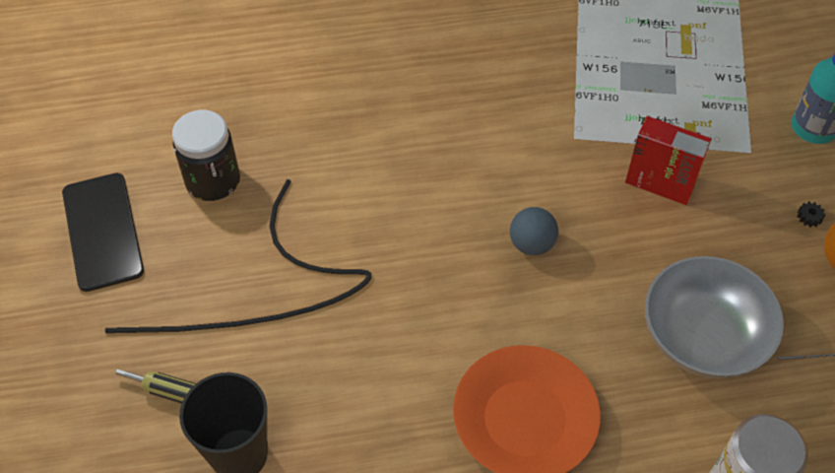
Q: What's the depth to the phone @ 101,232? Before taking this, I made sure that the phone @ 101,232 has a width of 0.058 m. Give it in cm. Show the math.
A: True span = 5.8 cm (your figure)
Opposite edges: (70, 238), (134, 225)
Span in pixels = √((134 − 70)² + (238 − 225)²) = 65 px
Focal length ≈ 1070 px
Distance = focal length × true span / span in pixels = 1070 × 5.8 / 65 = 95.5 cm
